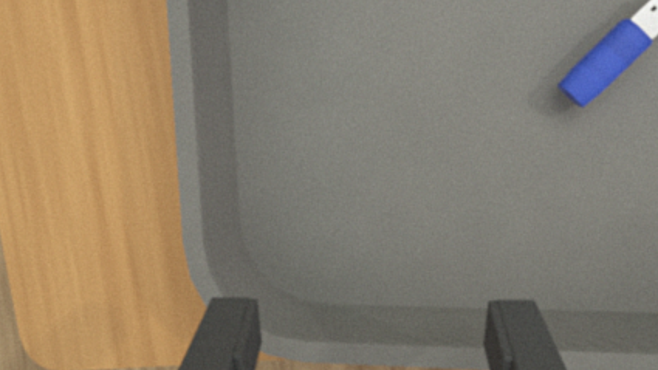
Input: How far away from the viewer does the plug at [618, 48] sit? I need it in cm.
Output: 15.3
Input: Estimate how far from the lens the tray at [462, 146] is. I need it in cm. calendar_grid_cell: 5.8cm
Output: 17.7
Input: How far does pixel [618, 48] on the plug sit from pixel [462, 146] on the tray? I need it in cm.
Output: 5.3
